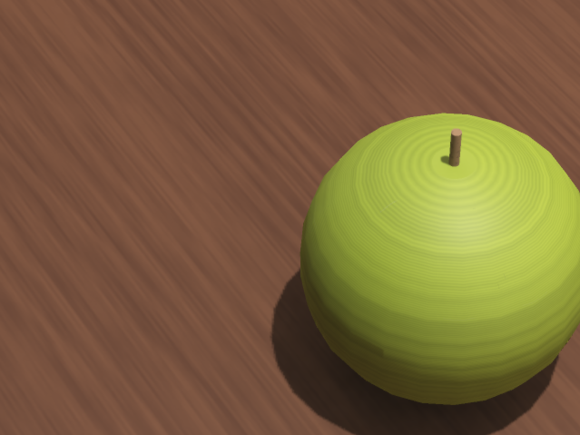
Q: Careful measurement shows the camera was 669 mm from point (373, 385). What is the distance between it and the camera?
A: 669 mm
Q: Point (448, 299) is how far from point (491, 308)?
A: 14 mm
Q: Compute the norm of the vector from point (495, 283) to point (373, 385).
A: 84 mm
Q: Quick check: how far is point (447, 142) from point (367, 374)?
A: 80 mm
